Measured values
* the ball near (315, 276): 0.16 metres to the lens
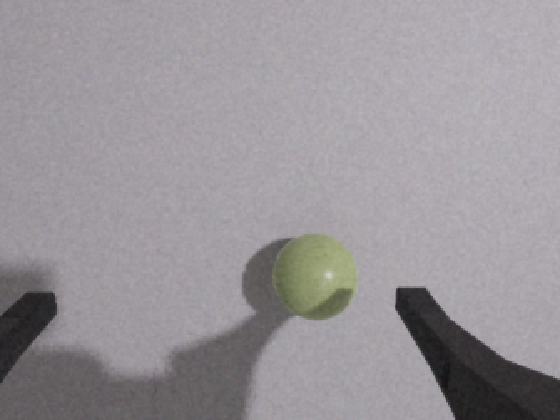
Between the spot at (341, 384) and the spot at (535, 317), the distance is 0.092 metres.
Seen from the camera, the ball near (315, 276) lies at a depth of 0.16 metres.
